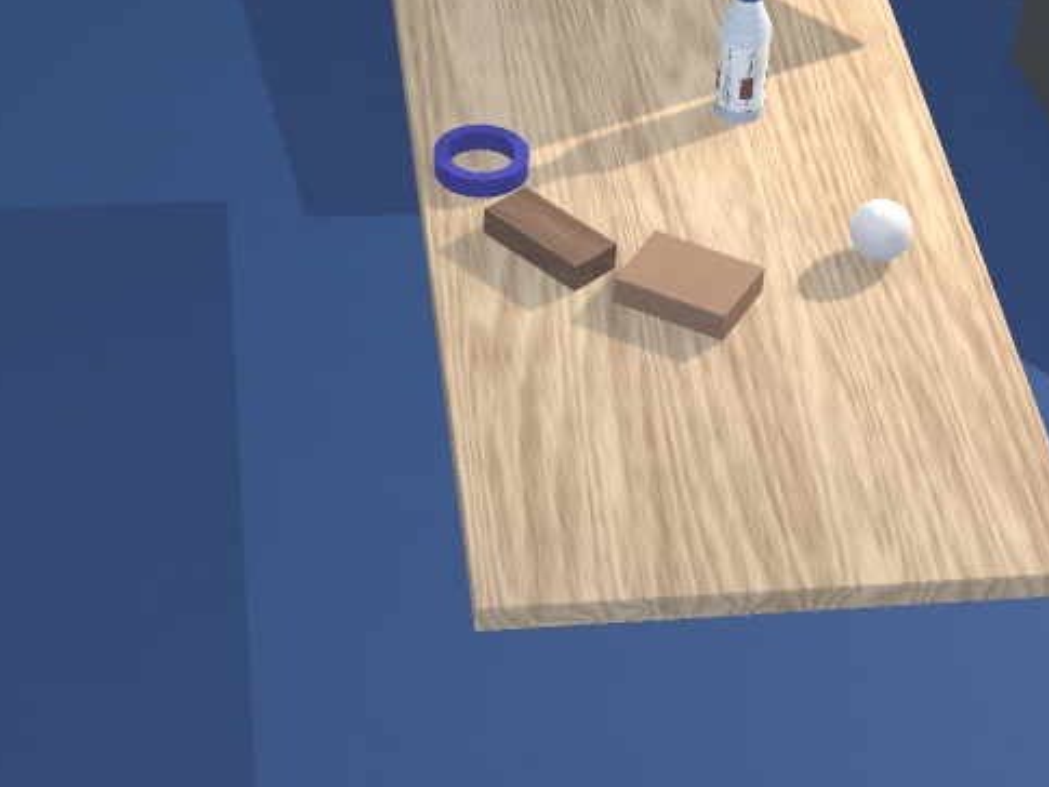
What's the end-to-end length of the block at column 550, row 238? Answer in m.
0.14
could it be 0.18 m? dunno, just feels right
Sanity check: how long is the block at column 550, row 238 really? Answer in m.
0.14
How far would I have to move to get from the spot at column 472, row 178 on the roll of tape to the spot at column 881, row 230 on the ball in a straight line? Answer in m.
0.45
